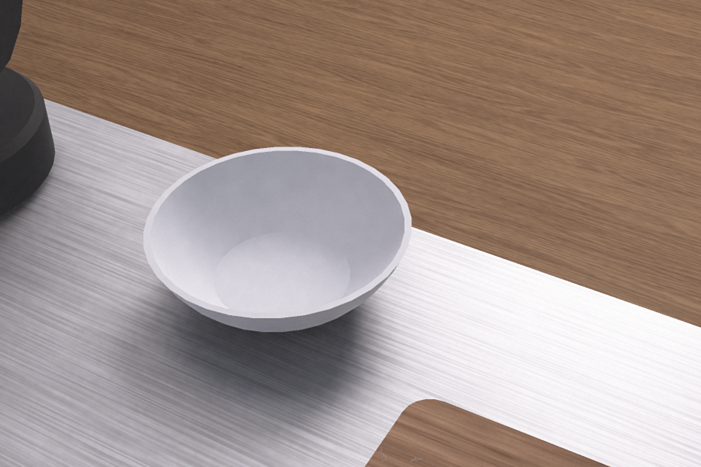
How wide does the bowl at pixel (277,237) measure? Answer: about 111 mm
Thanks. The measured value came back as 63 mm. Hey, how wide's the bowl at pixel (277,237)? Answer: 63 mm
